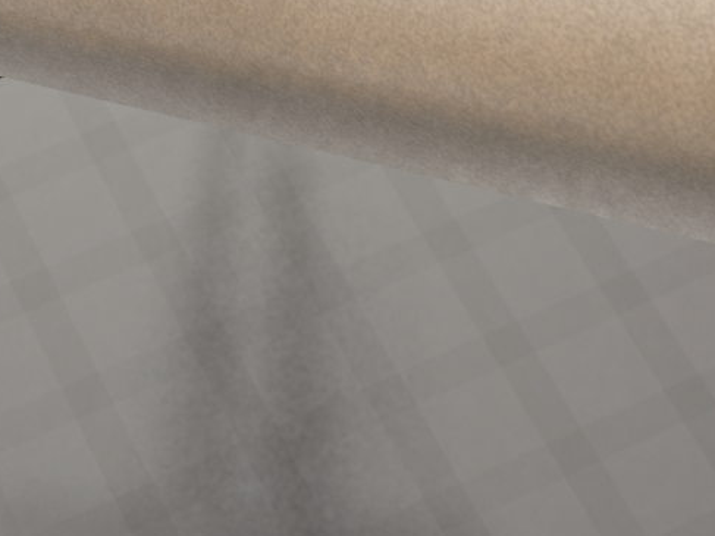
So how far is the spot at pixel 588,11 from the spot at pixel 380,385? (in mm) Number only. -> 415
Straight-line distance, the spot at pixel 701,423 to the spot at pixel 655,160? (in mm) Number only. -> 408
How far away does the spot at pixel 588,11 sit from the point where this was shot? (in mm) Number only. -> 190
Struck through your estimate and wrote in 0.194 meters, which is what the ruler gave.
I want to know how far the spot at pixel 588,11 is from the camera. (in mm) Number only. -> 194
